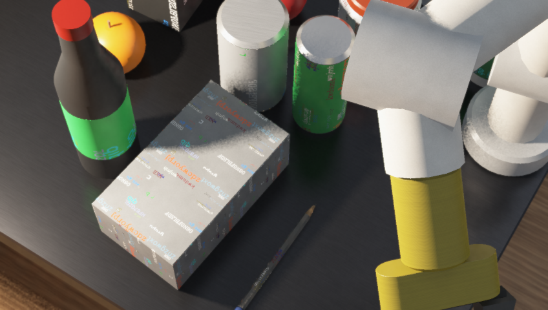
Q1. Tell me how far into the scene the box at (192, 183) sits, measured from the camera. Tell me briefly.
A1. Estimated at 91.2 centimeters.

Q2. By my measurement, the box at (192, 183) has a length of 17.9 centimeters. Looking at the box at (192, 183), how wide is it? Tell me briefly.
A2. 11.2 centimeters

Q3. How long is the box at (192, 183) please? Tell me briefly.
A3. 17.9 centimeters, as you mentioned.

